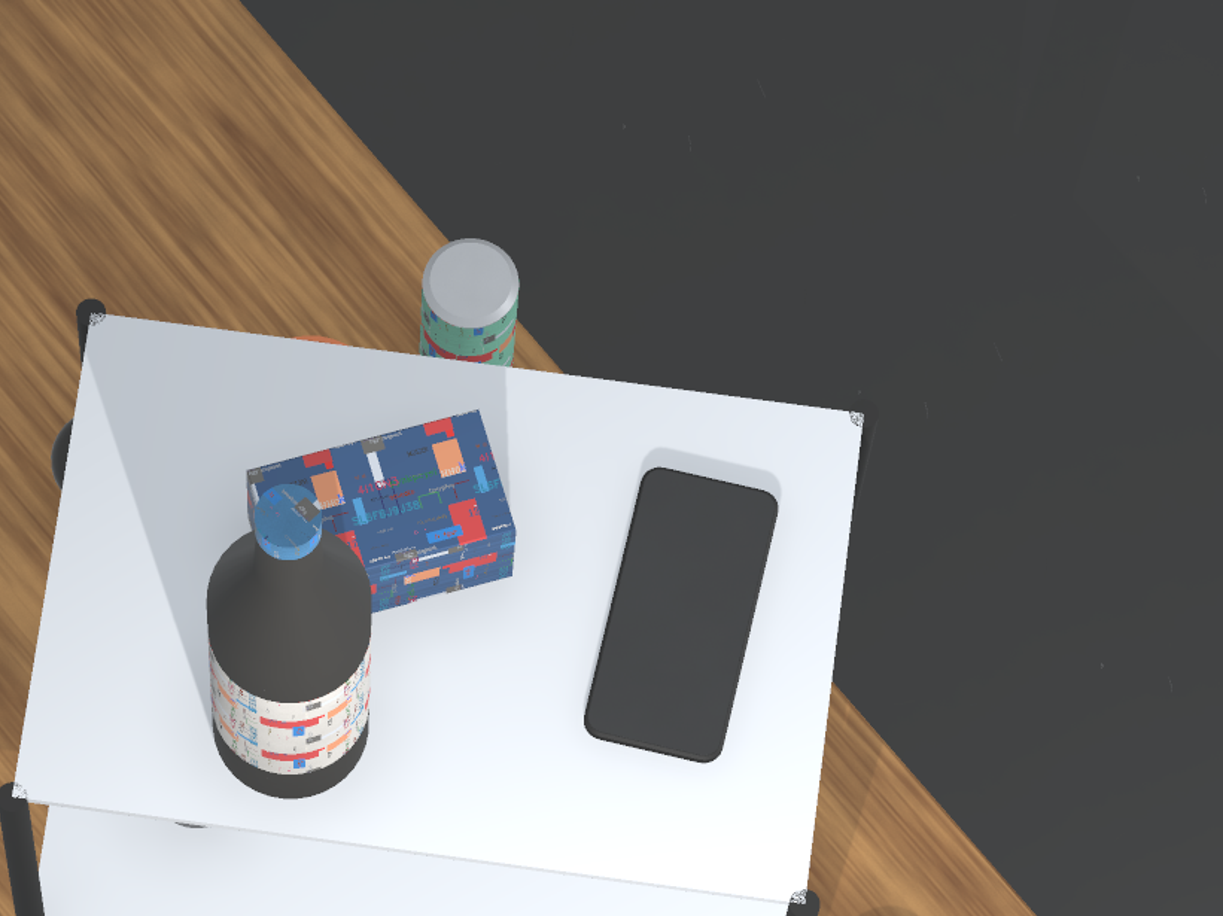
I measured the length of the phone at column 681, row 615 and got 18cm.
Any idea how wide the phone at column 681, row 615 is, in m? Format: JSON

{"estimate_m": 0.09}

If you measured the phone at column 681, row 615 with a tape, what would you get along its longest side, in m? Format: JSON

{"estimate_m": 0.18}

